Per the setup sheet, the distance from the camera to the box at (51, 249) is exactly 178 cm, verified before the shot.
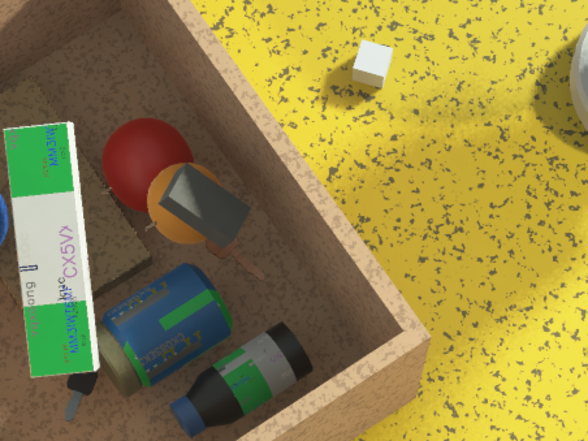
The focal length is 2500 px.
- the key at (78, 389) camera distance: 187 cm
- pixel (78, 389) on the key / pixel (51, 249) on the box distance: 14 cm
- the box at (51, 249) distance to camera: 178 cm
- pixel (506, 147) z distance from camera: 194 cm
